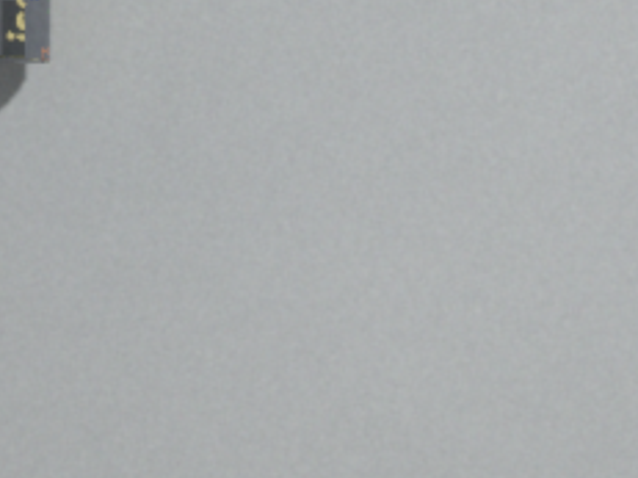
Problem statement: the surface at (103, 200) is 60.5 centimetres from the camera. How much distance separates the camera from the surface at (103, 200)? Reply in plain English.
The range from the camera to the surface at (103, 200) is 60.5 centimetres.

